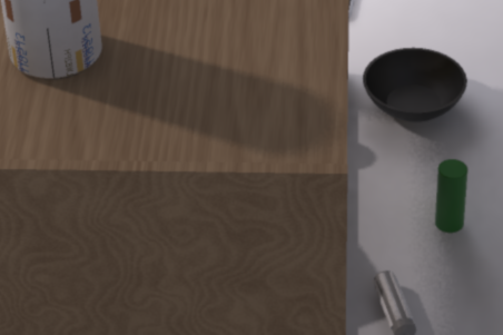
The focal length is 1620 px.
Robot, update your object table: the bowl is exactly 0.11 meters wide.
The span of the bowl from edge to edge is 0.11 meters.
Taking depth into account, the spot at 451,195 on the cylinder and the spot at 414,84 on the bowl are 0.24 meters apart.
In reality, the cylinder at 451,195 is 0.03 meters wide.
